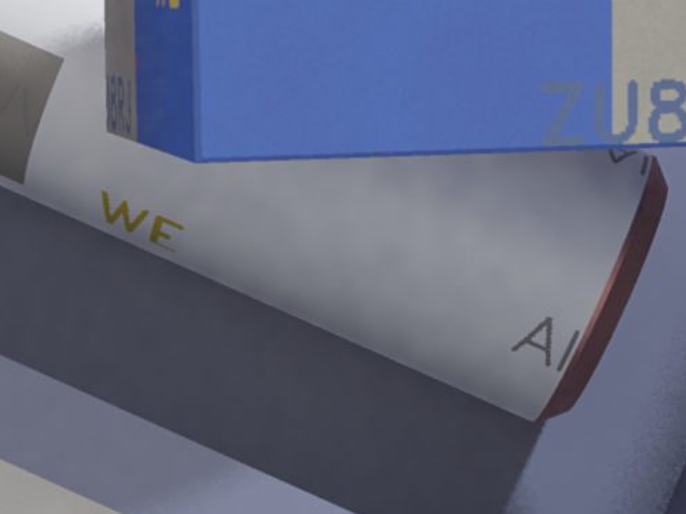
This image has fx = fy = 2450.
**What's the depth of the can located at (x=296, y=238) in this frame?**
about 42.6cm

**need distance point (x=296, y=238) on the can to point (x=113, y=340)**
about 6cm

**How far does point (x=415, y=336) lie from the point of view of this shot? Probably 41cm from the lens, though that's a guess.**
about 43.2cm

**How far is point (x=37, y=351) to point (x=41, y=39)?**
about 7.3cm

